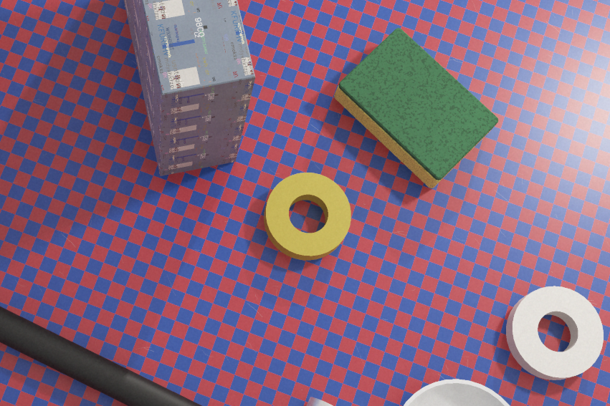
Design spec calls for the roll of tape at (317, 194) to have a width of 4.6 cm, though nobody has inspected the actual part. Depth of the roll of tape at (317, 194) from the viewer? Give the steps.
Actual size ≈ 6.7 cm
Endpoints: (271, 192), (342, 239)
Size in pixels = √((342 - 271)² + (239 - 192)²) = 85 px
Focal length ≈ 1250 px
Depth = focal length × actual size / size in pixels = 1250 × 6.7 / 85 = 98.5 cm
